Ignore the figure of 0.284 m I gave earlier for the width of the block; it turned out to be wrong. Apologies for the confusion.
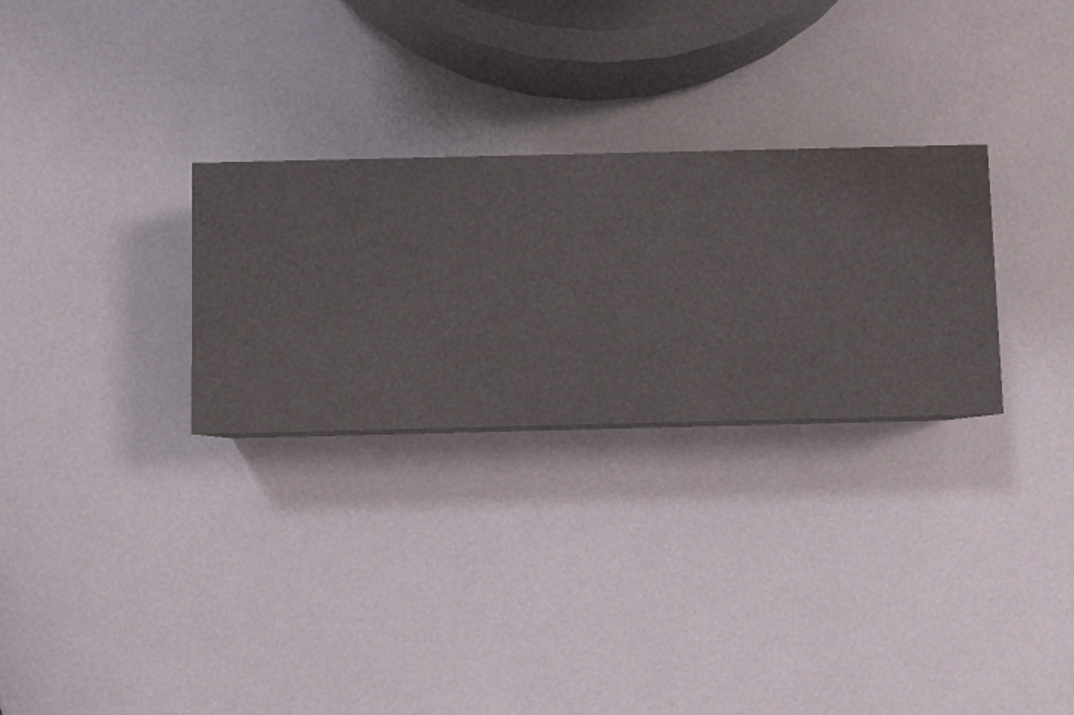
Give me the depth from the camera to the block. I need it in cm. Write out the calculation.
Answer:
Actual size ≈ 4.2 cm
Opposite edges: (591, 153), (597, 427)
Size in the image = √((597 − 591)² + (427 − 153)²) = 274 px
Focal length ≈ 1620 px
Distance = focal length × actual size / size in the image = 1620 × 4.2 / 274 = 24.8 cm
